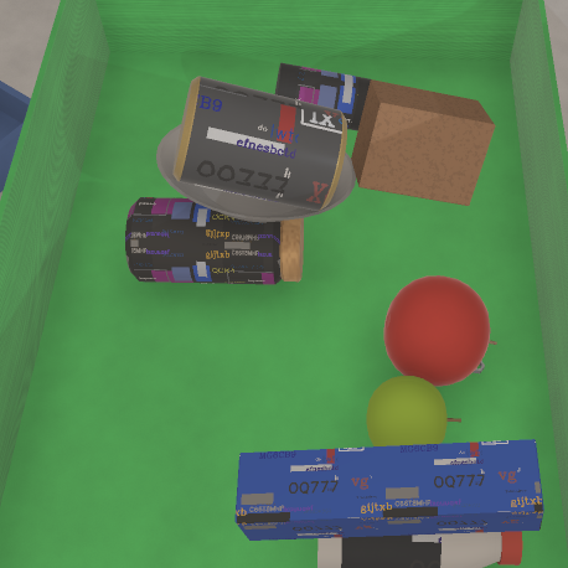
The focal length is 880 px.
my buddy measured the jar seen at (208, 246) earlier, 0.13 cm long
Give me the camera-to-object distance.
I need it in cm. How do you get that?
0.13 cm can't be right, so I'll go by the picture.
Real size ≈ 13.4 cm
Endpoints: (125, 239), (302, 243)
Apparent size = √((302 - 125)² + (243 - 239)²) = 177 px
Depth = focal length · real size / apparent size = 880 · 13.4 / 177 = 66.6 cm
